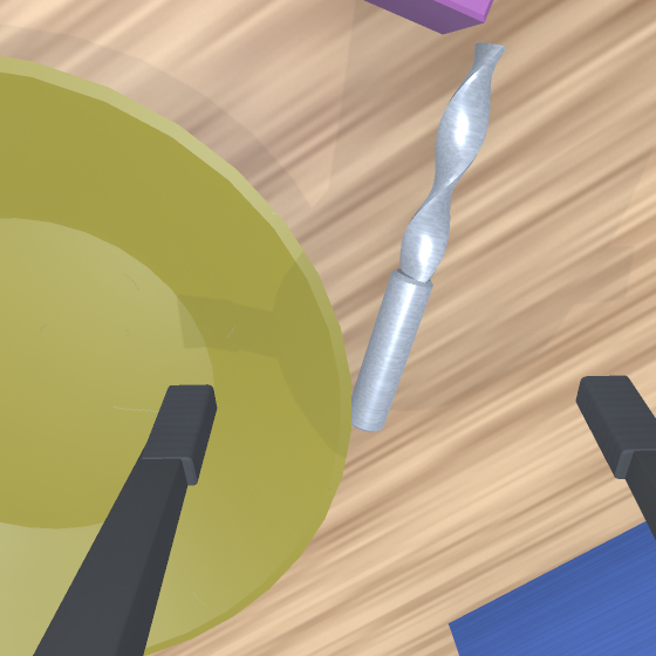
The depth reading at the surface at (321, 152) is 15.3 centimeters.
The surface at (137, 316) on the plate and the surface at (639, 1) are 15.2 centimeters apart.
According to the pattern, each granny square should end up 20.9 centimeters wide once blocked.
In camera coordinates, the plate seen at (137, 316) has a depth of 16.1 centimeters.
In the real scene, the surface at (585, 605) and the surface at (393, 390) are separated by 10.8 centimeters, point to point.
